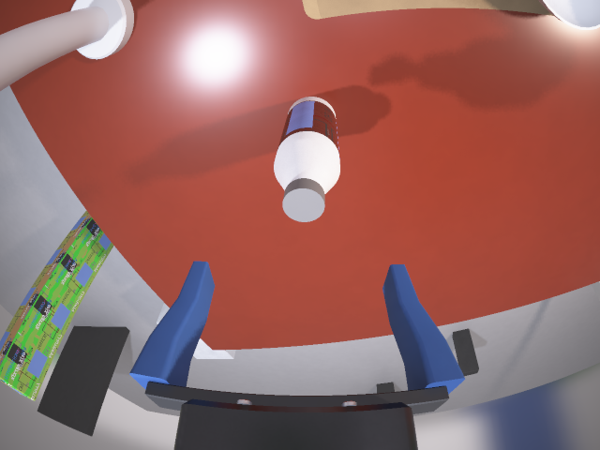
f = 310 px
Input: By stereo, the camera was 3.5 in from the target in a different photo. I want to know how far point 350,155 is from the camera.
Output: 14.7 in.
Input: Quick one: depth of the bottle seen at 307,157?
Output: 9.2 in.
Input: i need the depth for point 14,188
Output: 51.2 in.
